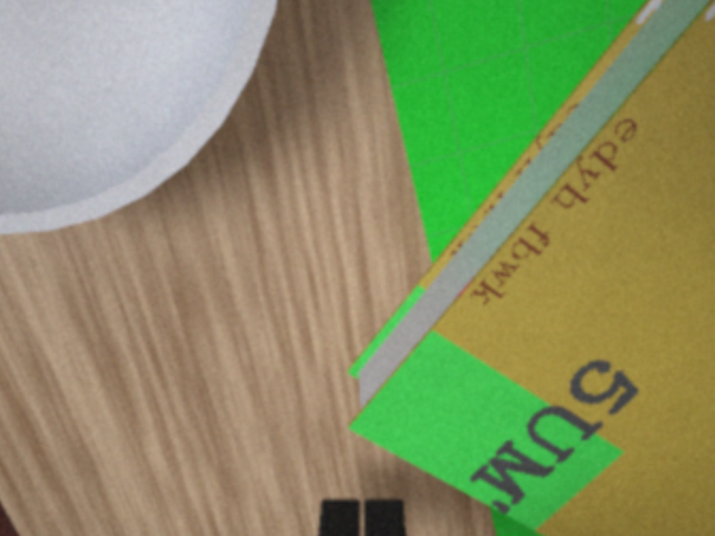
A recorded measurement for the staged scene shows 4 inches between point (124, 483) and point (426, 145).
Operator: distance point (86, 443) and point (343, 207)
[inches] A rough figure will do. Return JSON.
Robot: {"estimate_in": 3}
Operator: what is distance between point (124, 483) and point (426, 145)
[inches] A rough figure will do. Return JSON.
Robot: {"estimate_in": 4}
